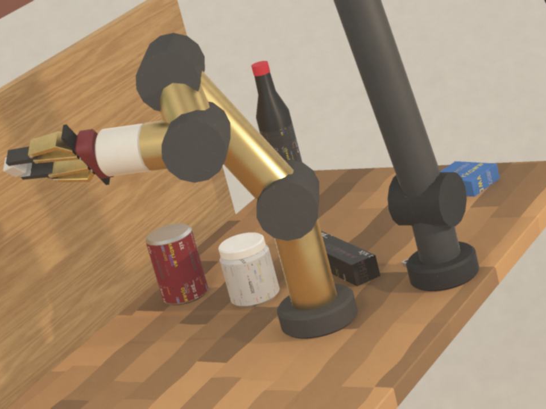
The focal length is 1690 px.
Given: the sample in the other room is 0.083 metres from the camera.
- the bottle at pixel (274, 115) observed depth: 2.94 metres
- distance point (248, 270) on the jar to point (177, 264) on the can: 0.13 metres
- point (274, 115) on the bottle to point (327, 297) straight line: 0.61 metres
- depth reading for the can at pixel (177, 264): 2.6 metres
